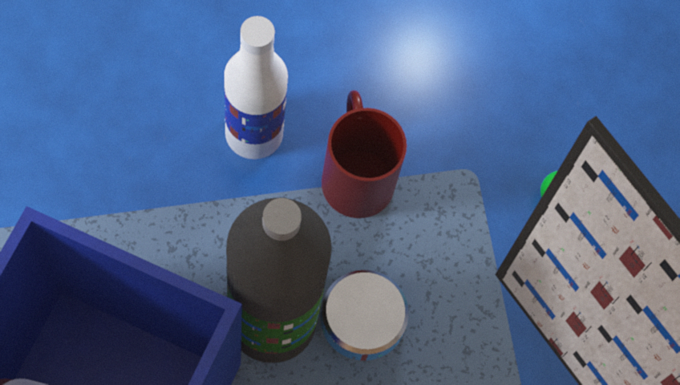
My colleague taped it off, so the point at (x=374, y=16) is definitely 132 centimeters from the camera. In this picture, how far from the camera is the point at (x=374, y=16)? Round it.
132 centimeters

